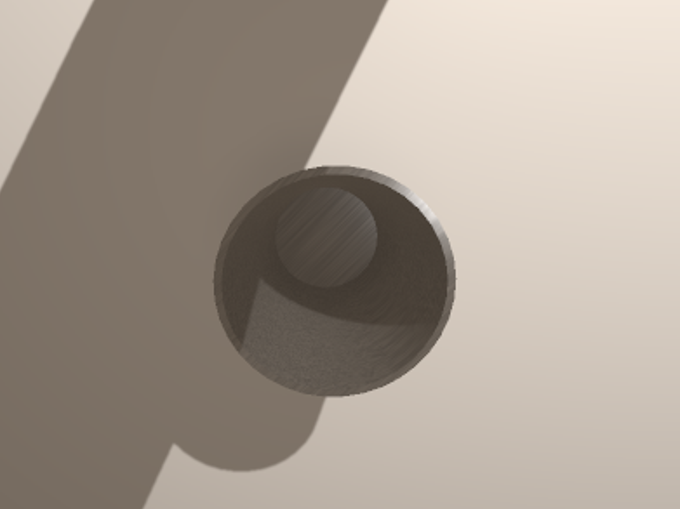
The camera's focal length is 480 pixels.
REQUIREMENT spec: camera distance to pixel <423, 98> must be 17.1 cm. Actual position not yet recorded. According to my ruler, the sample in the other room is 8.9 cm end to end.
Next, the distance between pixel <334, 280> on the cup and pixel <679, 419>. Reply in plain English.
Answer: Going straight from pixel <334, 280> on the cup to pixel <679, 419> covers 23.9 cm.
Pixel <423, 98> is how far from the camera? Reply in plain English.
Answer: Pixel <423, 98> is at a depth of 25.9 cm.
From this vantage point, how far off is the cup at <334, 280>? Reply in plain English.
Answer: Seen from the camera, the cup at <334, 280> lies at a depth of 27.5 cm.
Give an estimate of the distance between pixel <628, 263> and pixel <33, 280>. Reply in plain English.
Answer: The Euclidean distance from pixel <628, 263> to pixel <33, 280> measures 34.5 cm.
